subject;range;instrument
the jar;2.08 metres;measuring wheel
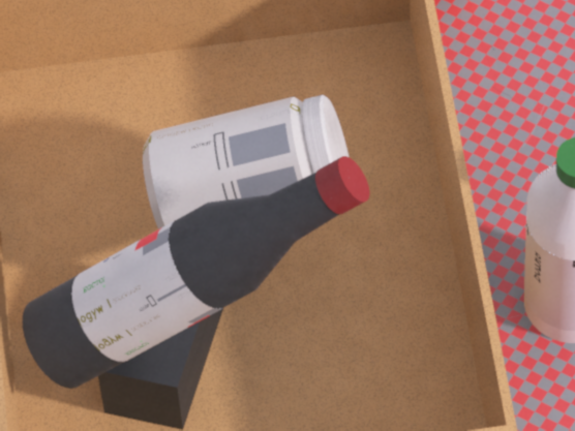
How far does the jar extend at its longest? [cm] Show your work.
Distance from the camera ≈ 208.0 cm (your figure)
Opposite edges: (146, 183), (339, 122)
Apparent size = √((339 - 146)² + (183 - 122)²) = 202 px
Focal length ≈ 3350 px
Physical size = distance from the camera × apparent size / focal length = 208.0 × 202 / 3350 = 12.5 cm
